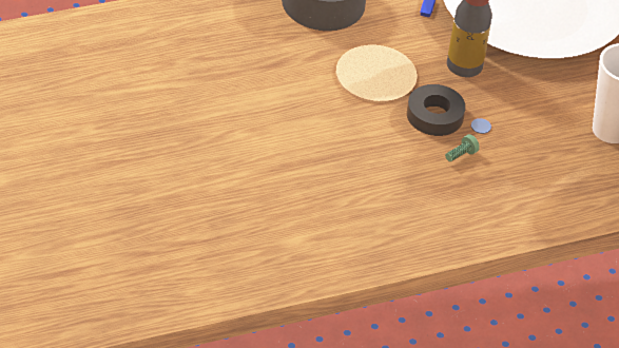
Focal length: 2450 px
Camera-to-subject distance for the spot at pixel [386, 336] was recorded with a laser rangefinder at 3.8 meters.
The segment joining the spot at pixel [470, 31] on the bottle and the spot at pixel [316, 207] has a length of 0.31 meters.
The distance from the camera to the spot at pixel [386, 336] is 3.8 meters.
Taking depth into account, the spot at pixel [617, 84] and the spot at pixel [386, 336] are 1.03 meters apart.
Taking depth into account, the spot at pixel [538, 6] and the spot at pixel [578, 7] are 0.05 meters apart.
